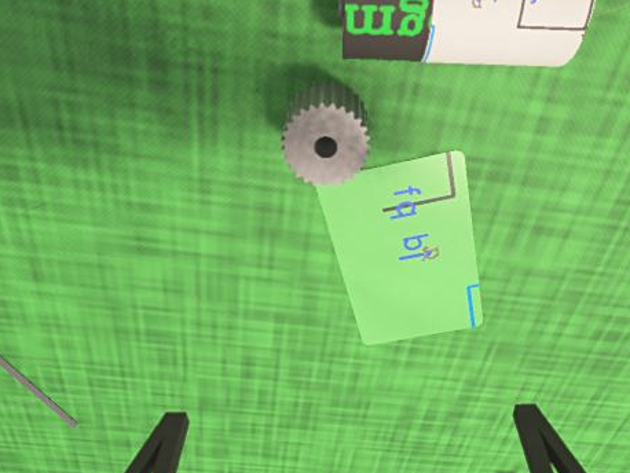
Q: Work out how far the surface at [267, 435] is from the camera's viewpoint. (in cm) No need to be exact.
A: 27
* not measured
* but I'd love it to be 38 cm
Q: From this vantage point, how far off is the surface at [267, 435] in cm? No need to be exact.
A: 27
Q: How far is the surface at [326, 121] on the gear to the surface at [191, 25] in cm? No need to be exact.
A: 5
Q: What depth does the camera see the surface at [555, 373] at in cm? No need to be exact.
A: 24
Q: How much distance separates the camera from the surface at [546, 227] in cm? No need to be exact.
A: 20
